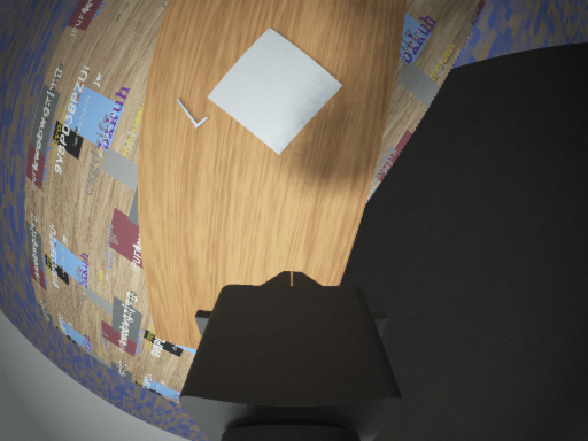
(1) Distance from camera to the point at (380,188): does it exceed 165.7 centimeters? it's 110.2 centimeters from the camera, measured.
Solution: No.
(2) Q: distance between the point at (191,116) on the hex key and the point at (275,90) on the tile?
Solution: 13.3 centimeters.
